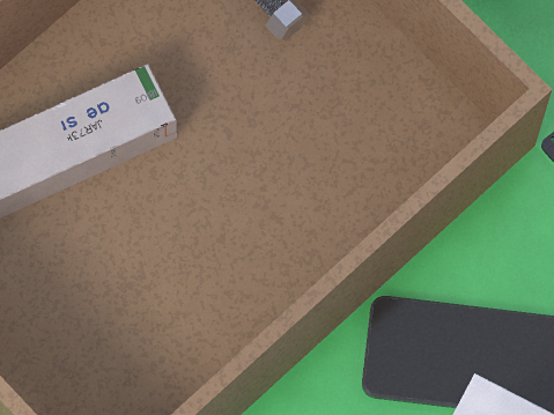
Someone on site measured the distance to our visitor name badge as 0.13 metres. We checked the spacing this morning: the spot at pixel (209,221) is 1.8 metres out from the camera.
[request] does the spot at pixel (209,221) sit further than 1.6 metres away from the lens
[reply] Yep.
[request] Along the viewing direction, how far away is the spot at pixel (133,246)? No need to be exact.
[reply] The depth is 1.8 metres.
